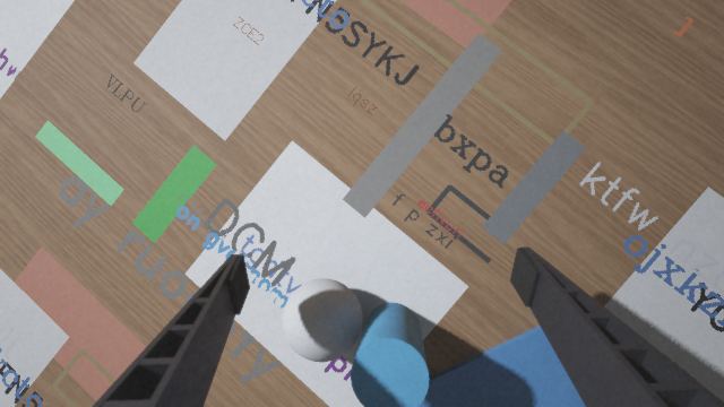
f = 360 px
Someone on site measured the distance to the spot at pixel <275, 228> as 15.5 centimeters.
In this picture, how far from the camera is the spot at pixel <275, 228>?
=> 15.5 centimeters
